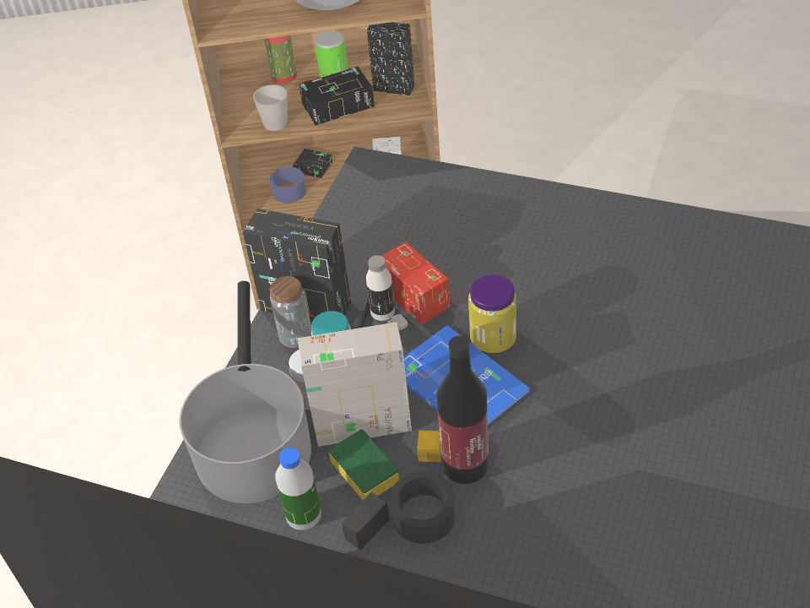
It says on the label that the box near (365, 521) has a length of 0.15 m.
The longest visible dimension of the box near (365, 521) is 0.15 m.
